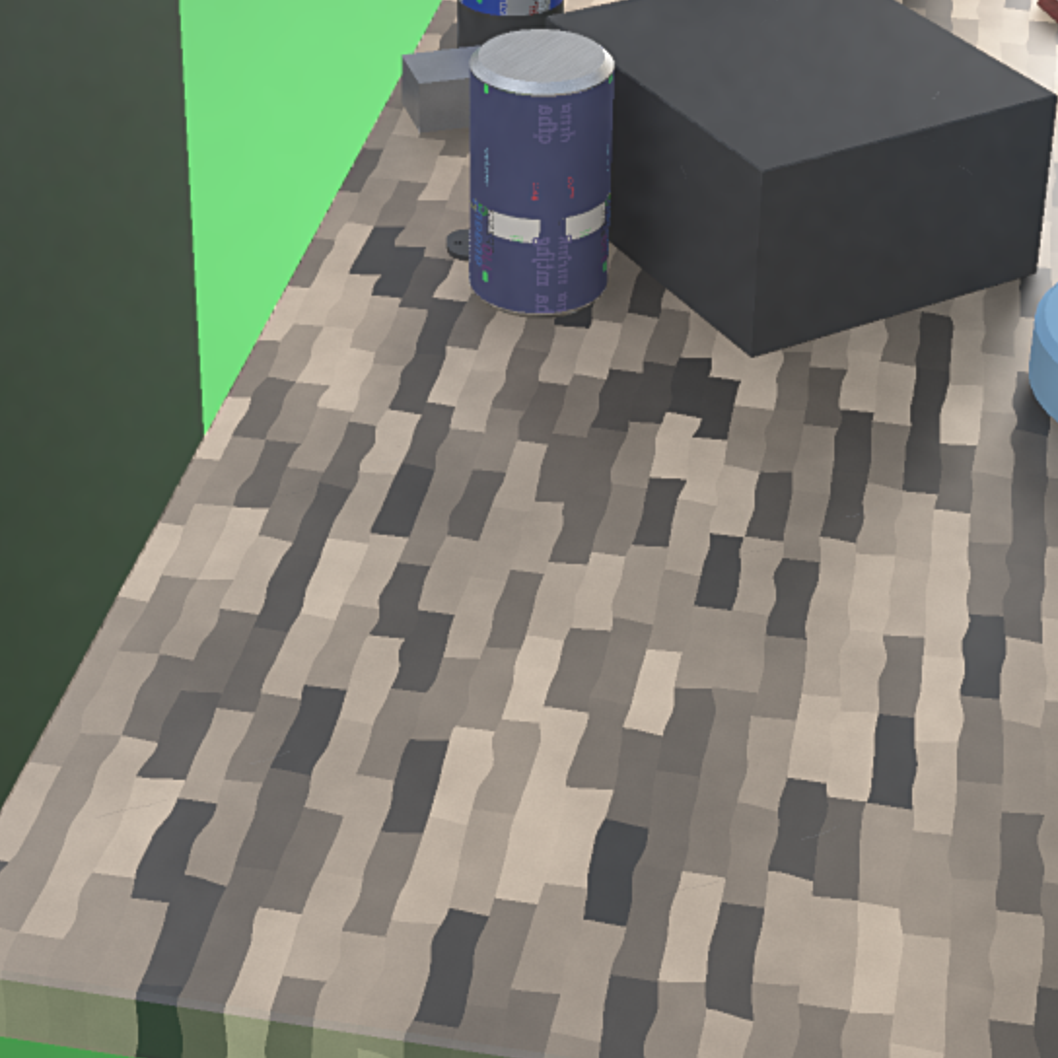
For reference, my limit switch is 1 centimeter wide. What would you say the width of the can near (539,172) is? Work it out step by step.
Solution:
Distance ≈ 118.6 cm
Opposite edges: (469, 174), (609, 174)
Size in pixels = 609 − 469 = 140 px
Focal length ≈ 2580 px
Physical size = distance × size in pixels / focal length = 118.6 × 140 / 2580 = 6.4 cm
